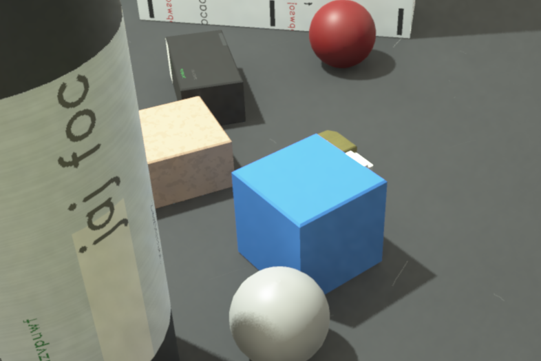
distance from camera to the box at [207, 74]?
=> 45 centimetres
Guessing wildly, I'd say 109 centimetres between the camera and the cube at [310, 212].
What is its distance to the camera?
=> 32 centimetres
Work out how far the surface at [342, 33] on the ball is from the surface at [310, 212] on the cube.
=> 19 centimetres
